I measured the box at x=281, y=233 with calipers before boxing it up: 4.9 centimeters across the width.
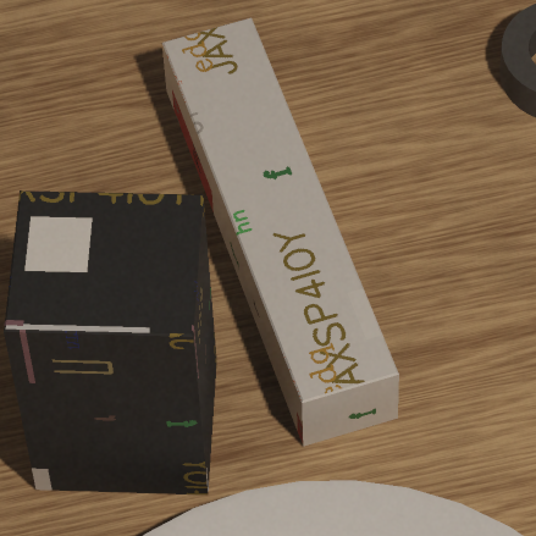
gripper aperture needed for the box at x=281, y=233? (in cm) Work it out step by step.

Physical size ≈ 4.9 cm, as given
No estimate is needed, so the answer is 4.9 cm.
